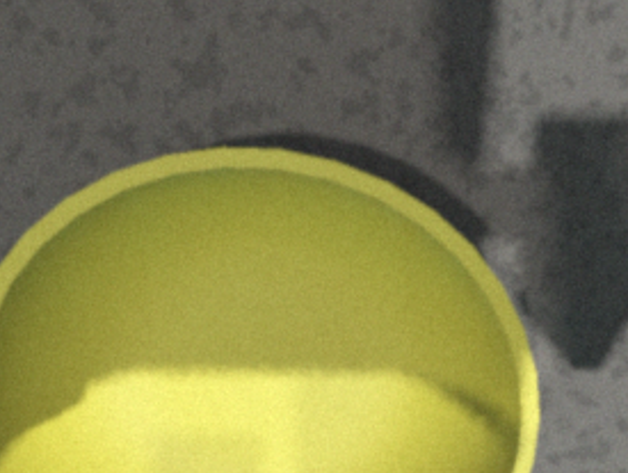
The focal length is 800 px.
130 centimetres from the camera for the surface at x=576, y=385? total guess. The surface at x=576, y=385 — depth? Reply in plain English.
Estimated at 17 centimetres.
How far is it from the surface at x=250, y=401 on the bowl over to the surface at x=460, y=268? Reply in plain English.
Approximately 6 centimetres.
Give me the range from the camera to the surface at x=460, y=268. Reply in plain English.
That's 14 centimetres.
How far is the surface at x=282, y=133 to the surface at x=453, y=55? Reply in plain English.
Approximately 3 centimetres.
